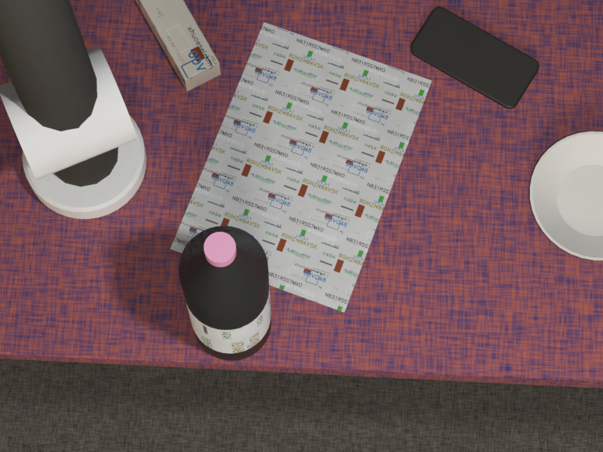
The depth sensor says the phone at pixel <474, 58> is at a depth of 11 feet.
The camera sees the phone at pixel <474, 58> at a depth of 11 feet.
